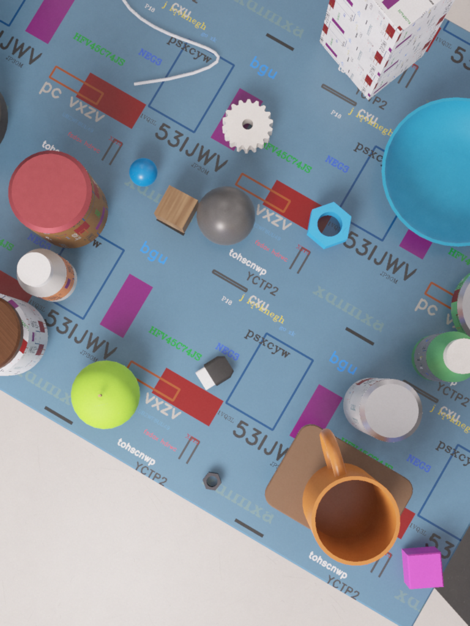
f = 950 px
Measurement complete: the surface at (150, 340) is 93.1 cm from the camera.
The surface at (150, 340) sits 93.1 cm from the camera.
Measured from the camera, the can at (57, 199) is 82.9 cm away.
